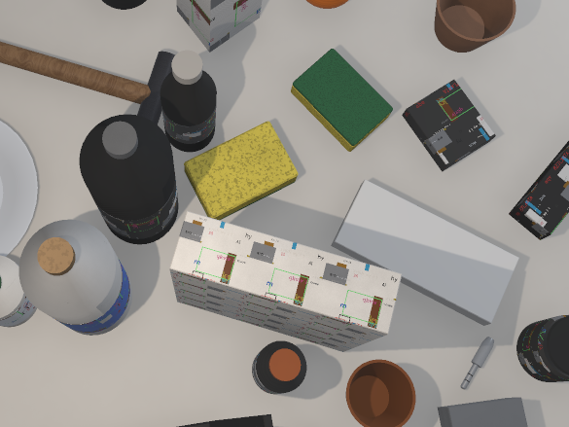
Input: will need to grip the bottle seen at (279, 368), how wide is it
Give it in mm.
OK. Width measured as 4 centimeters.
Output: 40
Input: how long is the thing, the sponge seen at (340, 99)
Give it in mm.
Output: 75
